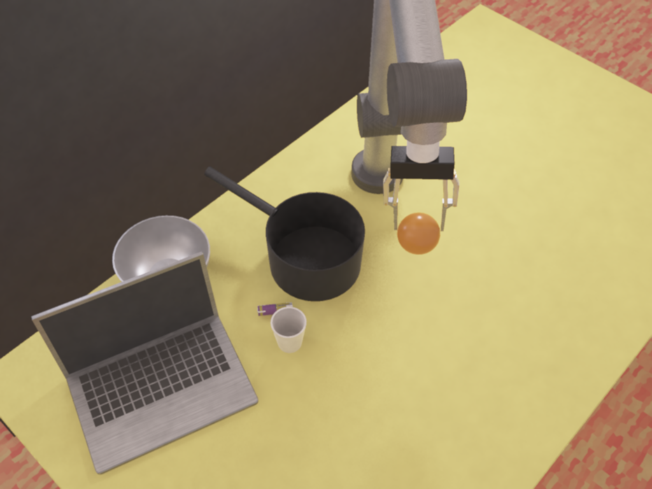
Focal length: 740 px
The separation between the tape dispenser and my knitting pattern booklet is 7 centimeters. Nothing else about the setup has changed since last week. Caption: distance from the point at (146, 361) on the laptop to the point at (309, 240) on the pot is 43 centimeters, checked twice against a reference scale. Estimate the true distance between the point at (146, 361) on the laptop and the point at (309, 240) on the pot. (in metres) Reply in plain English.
Straight line: 0.43 meters.
